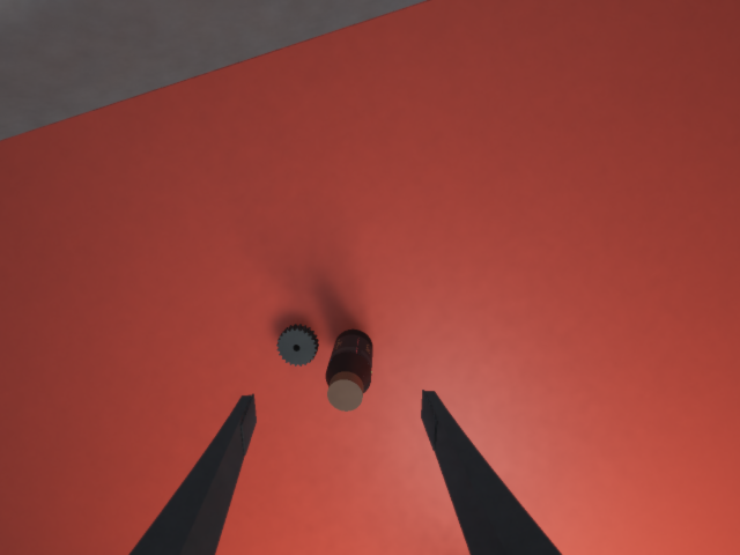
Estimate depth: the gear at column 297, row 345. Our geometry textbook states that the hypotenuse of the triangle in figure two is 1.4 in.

About 14.6 in.

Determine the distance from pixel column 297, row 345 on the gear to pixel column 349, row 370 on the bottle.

About 4 in.

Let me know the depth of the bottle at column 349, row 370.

About 11.5 in.

